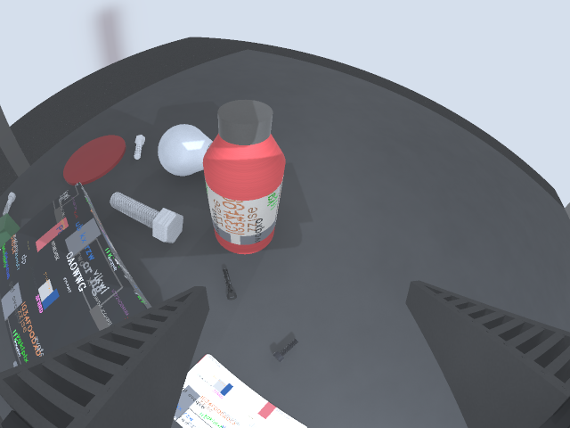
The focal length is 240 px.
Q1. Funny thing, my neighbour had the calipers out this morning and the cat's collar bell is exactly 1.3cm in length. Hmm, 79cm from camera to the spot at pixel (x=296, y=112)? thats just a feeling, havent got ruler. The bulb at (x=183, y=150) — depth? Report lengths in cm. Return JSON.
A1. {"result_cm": 19.6}

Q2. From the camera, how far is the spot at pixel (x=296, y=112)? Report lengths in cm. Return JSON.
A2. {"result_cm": 34.8}

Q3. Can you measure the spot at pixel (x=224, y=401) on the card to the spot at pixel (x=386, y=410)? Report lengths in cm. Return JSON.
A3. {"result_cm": 11.3}

